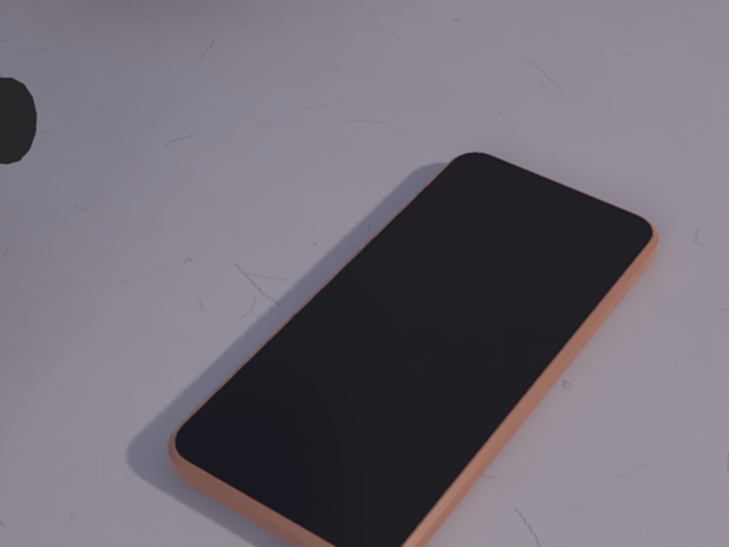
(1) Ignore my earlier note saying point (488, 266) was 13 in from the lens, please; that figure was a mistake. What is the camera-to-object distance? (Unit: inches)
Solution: 15.6 in
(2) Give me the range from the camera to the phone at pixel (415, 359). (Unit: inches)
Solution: 14.6 in
